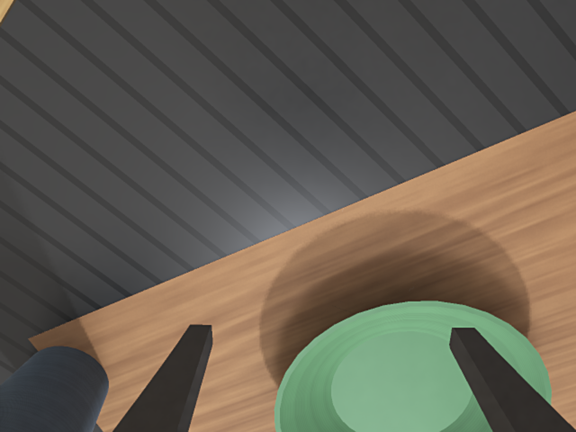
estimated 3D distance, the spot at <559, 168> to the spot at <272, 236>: 0.14m
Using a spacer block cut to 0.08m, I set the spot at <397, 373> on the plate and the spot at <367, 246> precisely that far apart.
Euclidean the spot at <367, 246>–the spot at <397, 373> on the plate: 0.08m
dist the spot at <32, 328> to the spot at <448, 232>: 0.23m
